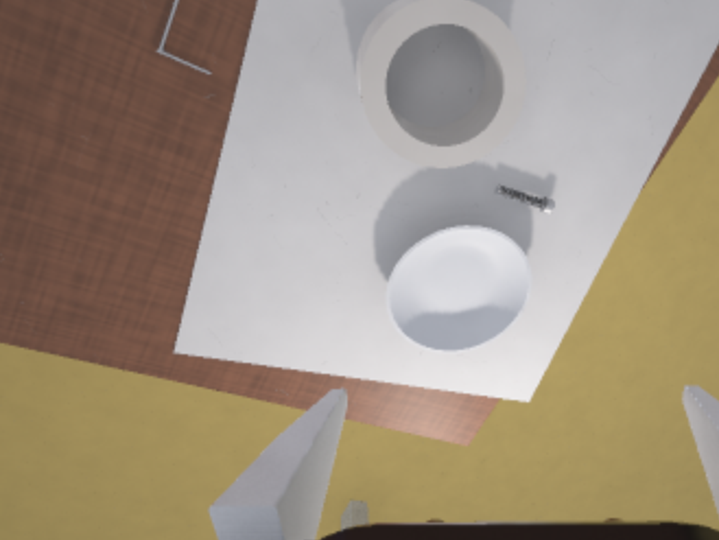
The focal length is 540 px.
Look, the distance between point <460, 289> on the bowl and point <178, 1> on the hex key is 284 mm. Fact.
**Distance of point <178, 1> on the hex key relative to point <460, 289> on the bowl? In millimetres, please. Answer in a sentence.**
The answer is 284 mm.

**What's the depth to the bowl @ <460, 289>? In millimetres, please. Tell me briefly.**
Depth: 463 mm.

